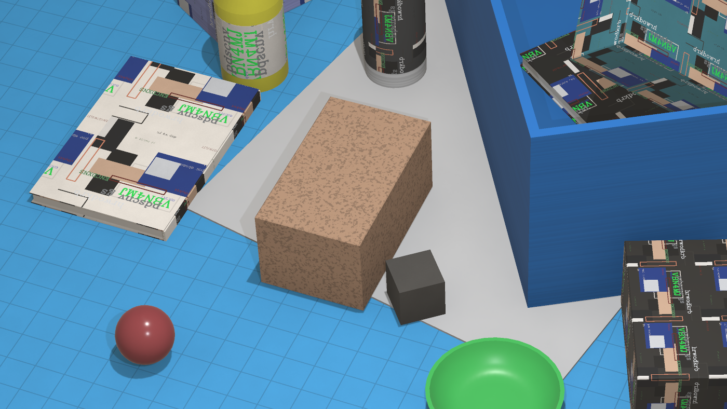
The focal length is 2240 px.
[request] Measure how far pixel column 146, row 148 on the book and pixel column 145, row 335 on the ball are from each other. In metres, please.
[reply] approximately 0.22 m
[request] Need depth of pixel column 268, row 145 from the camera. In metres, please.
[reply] approximately 1.77 m
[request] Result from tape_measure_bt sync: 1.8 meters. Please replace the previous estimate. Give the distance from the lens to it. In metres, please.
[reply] 1.8 m
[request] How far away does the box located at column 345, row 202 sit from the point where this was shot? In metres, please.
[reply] approximately 1.65 m
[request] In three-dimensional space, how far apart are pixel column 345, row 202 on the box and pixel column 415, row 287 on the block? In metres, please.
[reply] approximately 0.08 m
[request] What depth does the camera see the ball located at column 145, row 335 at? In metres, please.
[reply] approximately 1.61 m
